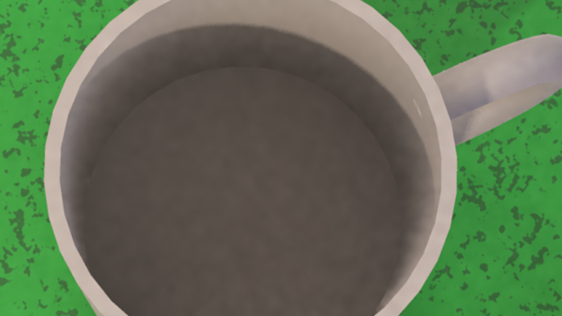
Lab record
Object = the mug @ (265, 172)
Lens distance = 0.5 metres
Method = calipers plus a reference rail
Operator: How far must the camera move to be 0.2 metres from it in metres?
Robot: 0.3 metres
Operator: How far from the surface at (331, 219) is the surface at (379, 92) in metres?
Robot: ~0.048 metres
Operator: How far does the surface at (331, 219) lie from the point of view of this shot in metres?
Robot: ~0.499 metres
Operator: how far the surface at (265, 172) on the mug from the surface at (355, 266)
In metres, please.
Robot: ~0.03 metres
